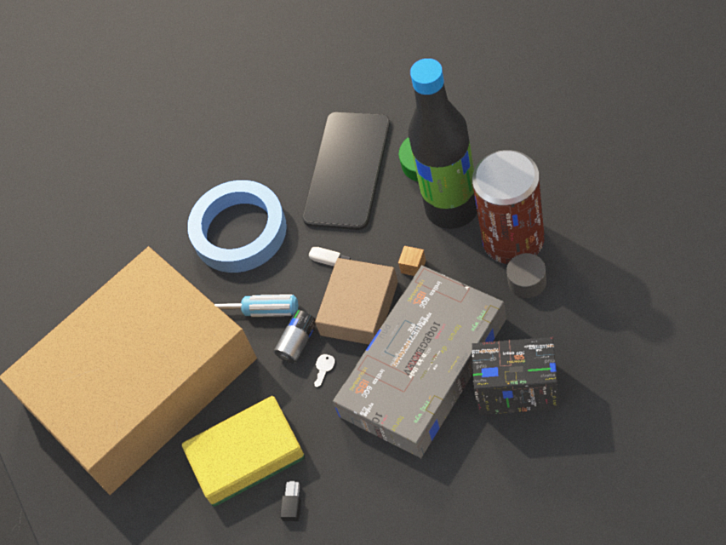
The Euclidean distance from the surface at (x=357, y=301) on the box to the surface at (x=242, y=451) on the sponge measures 0.2 m.
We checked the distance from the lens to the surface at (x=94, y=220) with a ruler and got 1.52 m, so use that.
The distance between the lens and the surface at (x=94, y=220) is 1.52 m.
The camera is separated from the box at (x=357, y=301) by 1.37 m.
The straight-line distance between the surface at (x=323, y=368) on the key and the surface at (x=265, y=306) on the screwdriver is 0.09 m.
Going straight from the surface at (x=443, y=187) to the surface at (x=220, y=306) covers 0.27 m.
